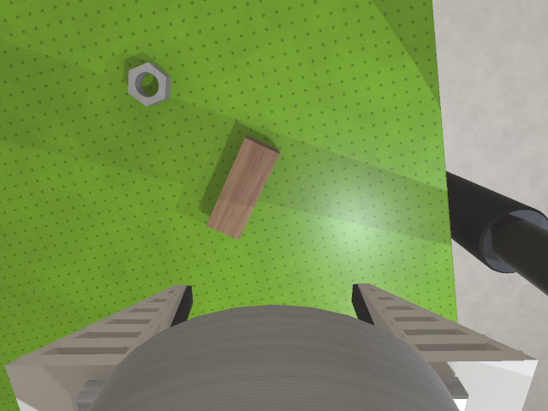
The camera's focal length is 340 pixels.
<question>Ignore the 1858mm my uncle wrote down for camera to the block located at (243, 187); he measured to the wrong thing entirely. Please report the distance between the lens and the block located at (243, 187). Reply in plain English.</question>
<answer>The z-distance from the camera to the block located at (243, 187) is 387mm.</answer>
